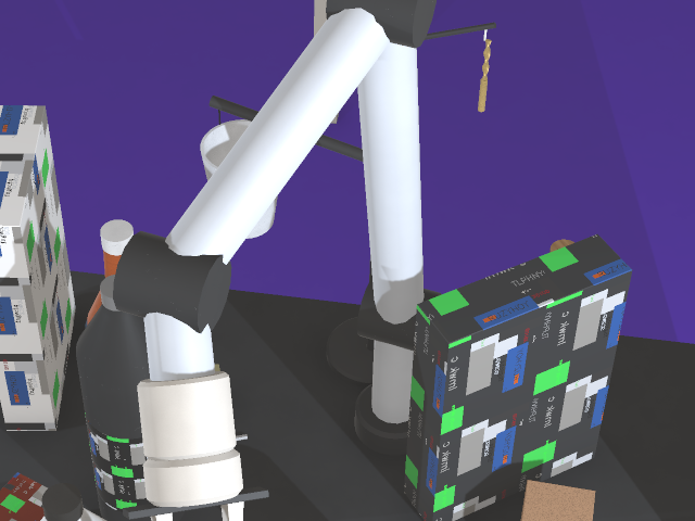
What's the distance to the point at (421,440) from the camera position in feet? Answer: about 4.9 feet
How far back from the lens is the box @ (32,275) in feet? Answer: about 4.9 feet
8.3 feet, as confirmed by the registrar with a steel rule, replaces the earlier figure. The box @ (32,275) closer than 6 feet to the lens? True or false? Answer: false
